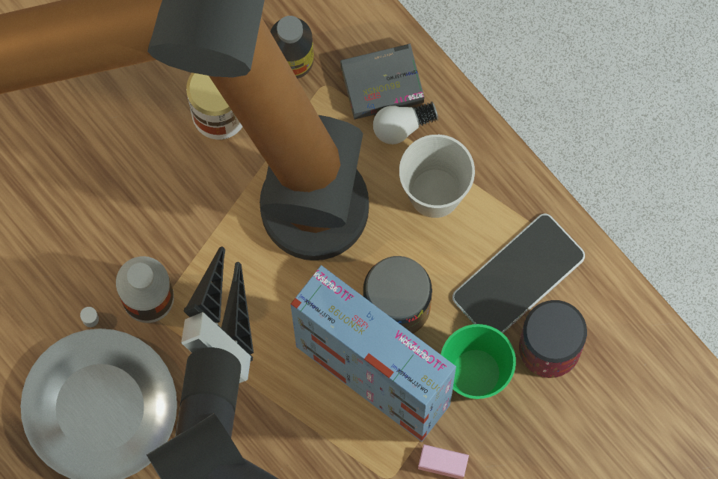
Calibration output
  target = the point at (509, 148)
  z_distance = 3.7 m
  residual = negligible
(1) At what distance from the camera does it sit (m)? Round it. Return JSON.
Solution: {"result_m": 3.7}
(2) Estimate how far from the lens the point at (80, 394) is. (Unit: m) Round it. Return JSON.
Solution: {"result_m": 3.6}
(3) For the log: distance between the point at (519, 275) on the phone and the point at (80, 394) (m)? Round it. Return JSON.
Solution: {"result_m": 0.5}
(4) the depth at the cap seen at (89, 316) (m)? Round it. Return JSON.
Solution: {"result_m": 3.6}
